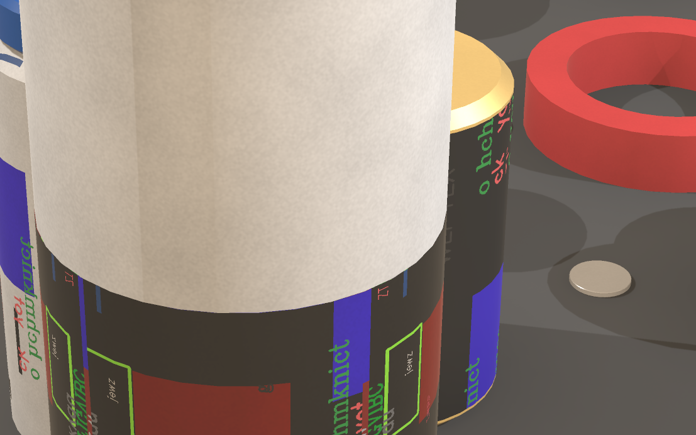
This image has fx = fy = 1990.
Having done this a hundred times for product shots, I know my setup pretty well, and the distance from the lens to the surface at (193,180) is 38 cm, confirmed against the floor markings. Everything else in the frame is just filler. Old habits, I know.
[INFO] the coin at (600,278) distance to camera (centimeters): 70.1
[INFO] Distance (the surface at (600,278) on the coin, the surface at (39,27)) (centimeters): 35.3
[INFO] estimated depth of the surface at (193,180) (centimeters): 38
